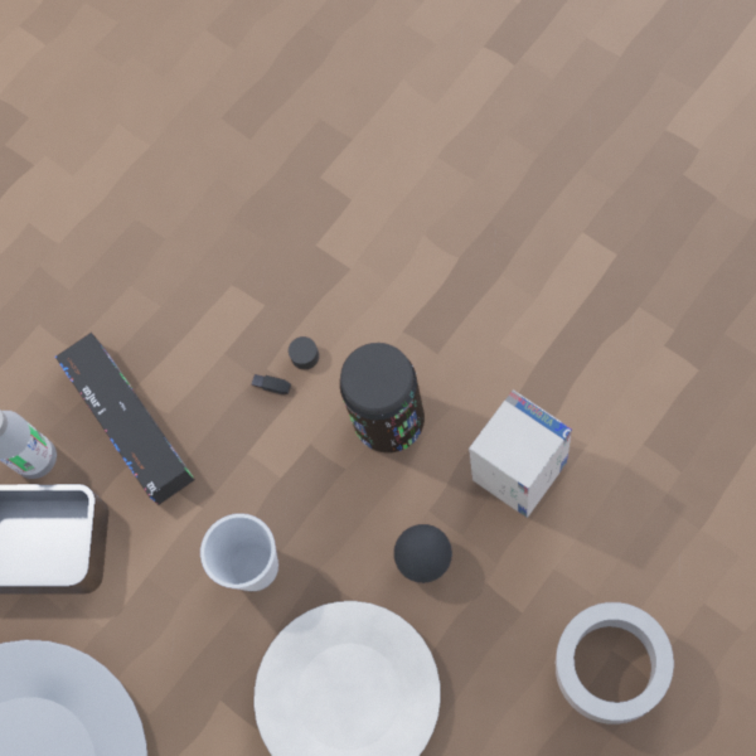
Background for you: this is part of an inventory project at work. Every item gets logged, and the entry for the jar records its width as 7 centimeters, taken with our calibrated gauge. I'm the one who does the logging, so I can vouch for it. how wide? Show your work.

Physical size = 7.0 cm (given)
There's nothing to calculate: the width is 7.0 cm.
